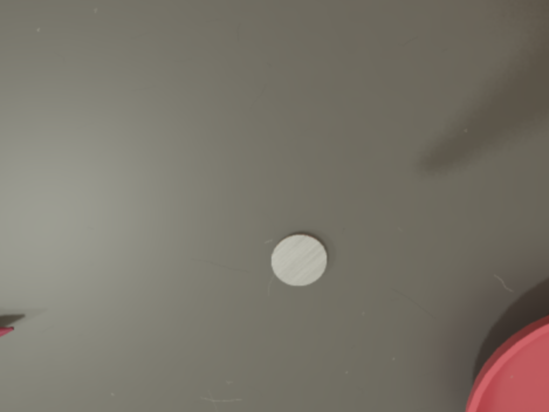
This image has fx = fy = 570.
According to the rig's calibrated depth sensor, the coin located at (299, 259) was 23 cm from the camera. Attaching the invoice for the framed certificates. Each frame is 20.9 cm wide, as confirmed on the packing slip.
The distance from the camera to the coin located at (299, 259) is 23 cm.
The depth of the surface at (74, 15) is 19.9 cm.
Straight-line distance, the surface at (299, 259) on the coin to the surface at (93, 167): 8.8 cm.
